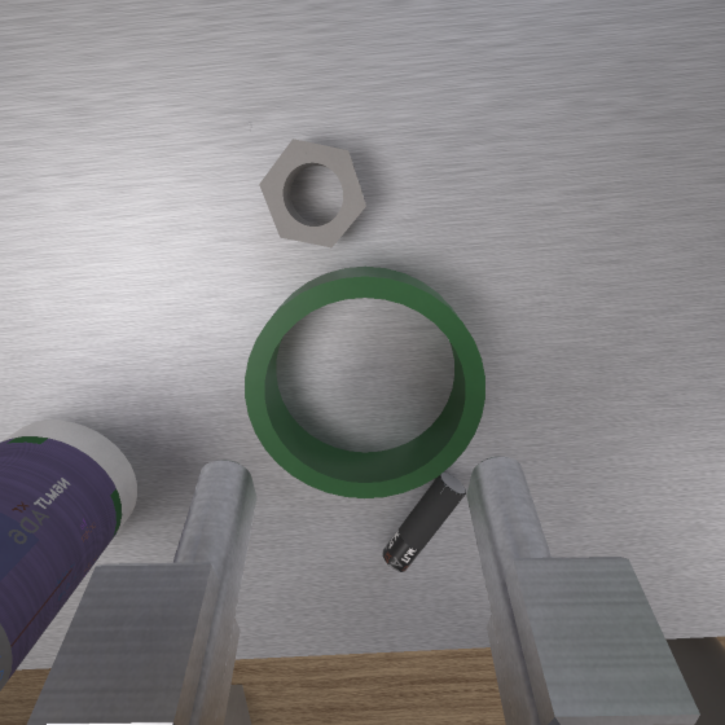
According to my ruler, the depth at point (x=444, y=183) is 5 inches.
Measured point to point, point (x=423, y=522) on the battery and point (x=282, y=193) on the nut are 4 inches apart.
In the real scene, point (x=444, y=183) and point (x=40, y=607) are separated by 6 inches, point to point.
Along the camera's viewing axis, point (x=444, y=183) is 5 inches out.
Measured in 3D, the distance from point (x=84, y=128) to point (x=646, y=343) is 7 inches.
